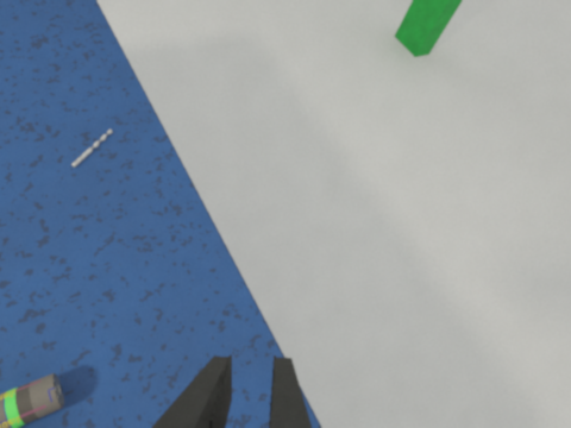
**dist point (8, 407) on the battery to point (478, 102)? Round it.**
209cm

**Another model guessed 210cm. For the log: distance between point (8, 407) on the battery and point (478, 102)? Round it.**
209cm

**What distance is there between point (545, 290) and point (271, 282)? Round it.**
97cm

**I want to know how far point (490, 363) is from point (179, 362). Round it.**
115cm

